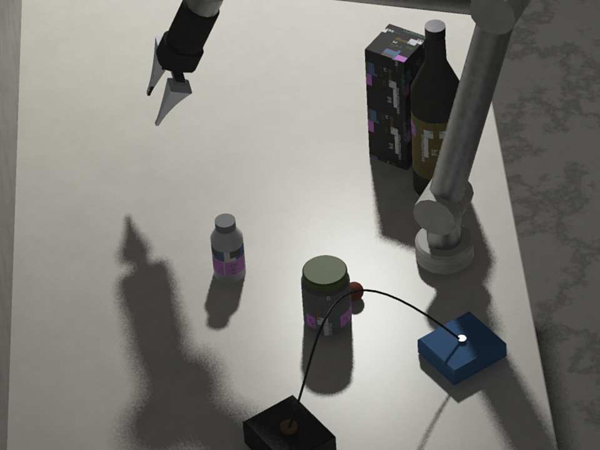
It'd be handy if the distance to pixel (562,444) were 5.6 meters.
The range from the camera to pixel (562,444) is 4.36 meters.
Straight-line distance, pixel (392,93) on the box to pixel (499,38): 0.43 meters.
